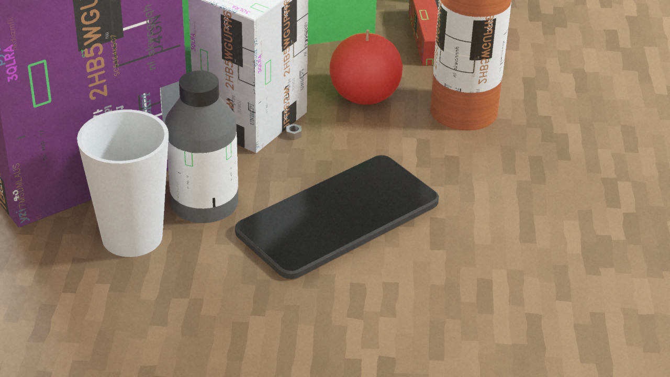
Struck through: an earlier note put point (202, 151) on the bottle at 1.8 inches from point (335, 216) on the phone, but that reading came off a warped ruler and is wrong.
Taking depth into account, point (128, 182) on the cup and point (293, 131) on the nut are 8.4 inches apart.
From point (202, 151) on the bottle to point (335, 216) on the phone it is 4.8 inches.
